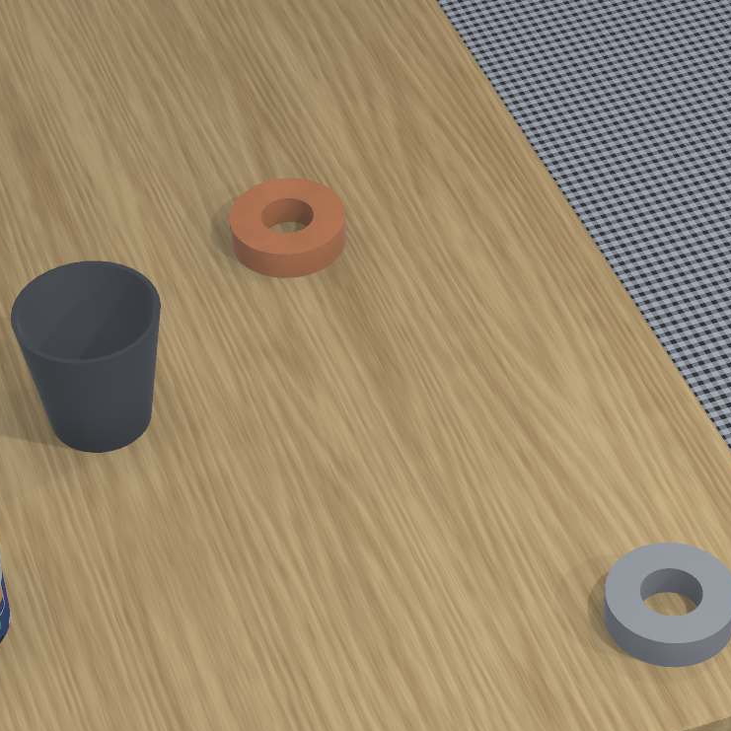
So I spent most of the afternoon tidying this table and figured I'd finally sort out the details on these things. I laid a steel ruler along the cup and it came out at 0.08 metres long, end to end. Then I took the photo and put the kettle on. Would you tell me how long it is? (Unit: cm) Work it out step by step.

True span ≈ 8.0 cm (as stated)
So the length is 8.0 cm.
